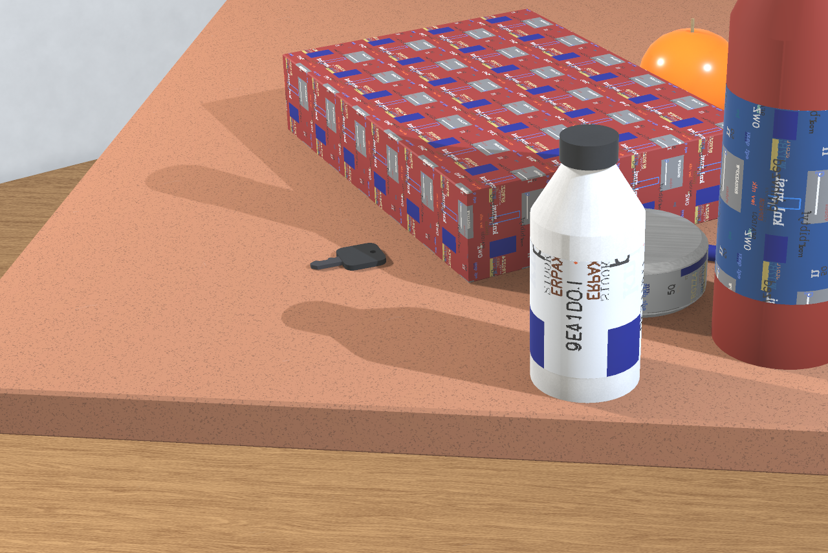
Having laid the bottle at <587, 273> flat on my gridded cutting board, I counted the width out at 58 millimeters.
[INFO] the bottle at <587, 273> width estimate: 58 millimeters
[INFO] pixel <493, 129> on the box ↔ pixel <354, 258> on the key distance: 126 millimeters
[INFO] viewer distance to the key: 986 millimeters
